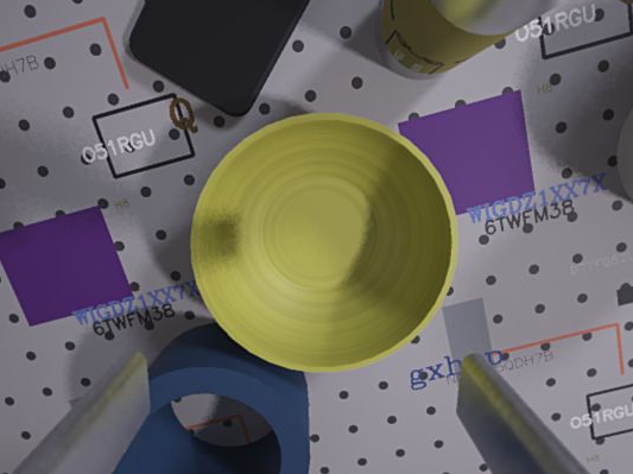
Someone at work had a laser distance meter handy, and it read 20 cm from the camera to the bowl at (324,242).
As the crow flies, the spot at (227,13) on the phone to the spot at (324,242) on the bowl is 12.9 cm.
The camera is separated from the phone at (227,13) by 16.7 cm.
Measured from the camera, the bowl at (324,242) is 20 cm away.
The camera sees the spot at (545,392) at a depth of 23.3 cm.
